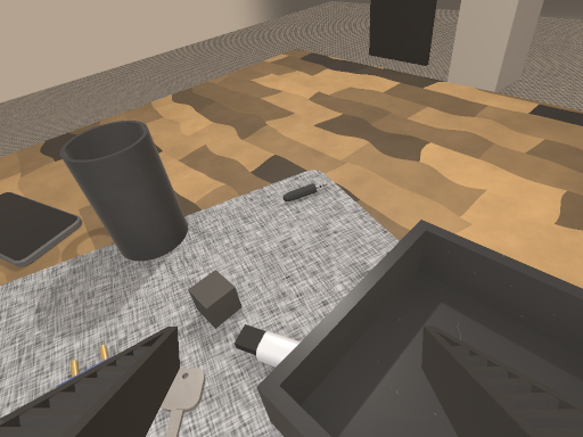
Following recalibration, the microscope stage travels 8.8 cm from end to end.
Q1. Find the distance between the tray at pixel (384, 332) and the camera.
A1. 23.1 cm

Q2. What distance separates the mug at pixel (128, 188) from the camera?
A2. 26.7 cm

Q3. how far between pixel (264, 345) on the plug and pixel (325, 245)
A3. 10.9 cm

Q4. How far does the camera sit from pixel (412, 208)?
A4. 32.9 cm

